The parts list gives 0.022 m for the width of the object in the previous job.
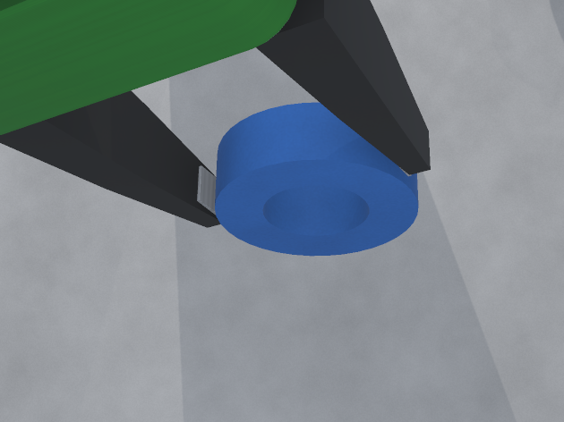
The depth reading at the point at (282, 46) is 0.269 m.
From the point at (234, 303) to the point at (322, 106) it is 0.367 m.
